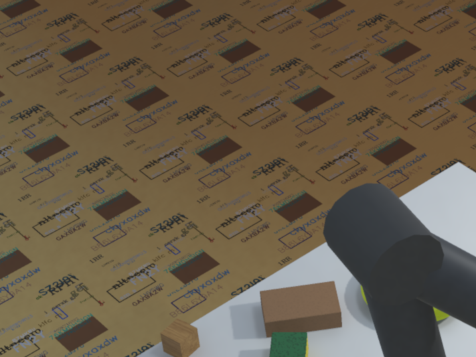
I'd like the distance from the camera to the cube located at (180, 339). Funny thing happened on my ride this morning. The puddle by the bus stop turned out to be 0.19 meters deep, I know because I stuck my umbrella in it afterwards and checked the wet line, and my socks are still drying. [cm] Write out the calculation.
Real size: about 6.5 cm
Opposite edges: (165, 352), (194, 327)
Size in the image = sqrt((194 - 165)^2 + (352 - 327)^2) = 38 px
Focal length: about 1490 px
Depth = focal length * real size / size in the image = 1490 * 6.5 / 38 = 254.9 cm
